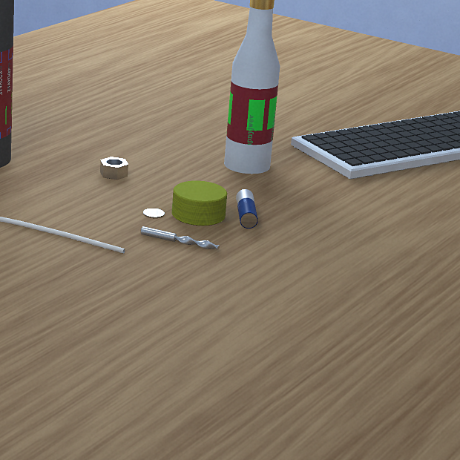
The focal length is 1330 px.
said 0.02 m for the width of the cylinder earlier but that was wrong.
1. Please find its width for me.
About 0.06 m across.
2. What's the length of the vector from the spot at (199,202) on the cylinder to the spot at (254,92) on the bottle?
0.2 m or so.
